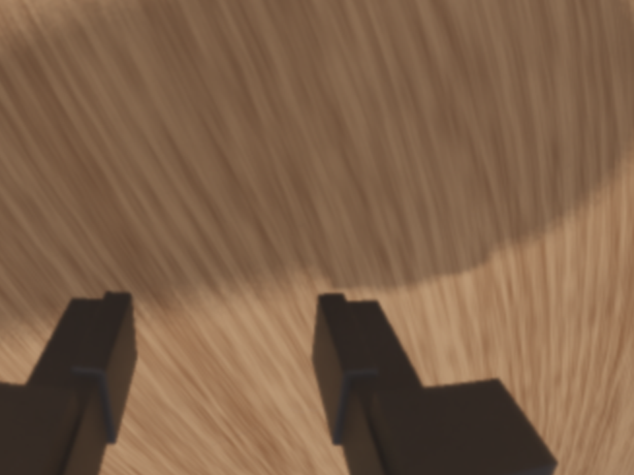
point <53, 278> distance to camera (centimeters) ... 13.5
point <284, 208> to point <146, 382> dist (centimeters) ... 8.3
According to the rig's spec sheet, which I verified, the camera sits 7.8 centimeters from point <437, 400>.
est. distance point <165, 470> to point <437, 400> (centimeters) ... 16.4
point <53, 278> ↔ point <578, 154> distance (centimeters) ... 15.6
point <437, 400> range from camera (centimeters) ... 7.8
